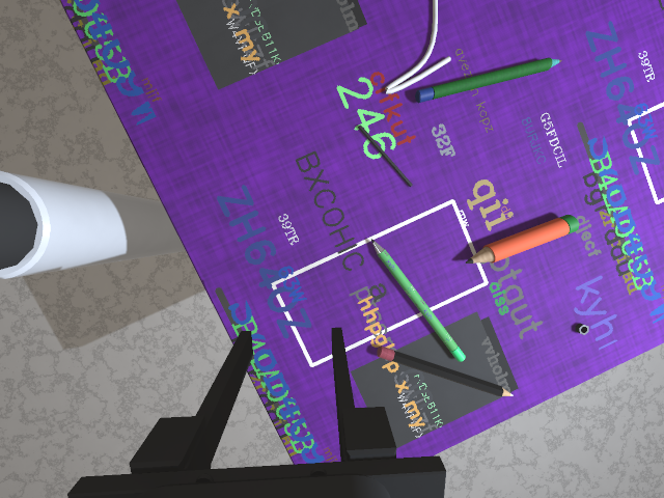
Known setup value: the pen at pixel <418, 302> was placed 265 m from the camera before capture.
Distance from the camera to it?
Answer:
It looks closer to 265mm, so I'd double-check that 265 m.
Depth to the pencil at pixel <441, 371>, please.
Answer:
Approximately 270mm.
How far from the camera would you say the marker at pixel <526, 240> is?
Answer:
Close to 259mm.
